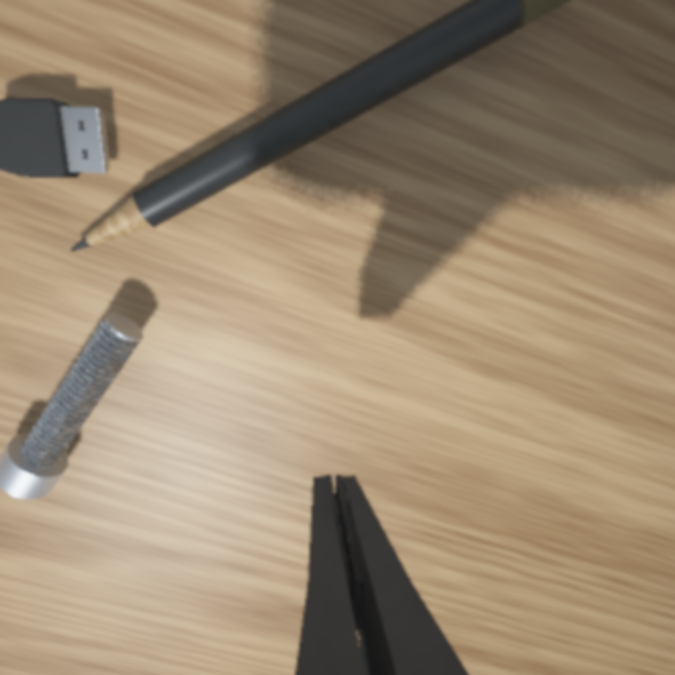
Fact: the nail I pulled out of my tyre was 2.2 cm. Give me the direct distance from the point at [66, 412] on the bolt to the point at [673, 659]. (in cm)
25.4 cm.
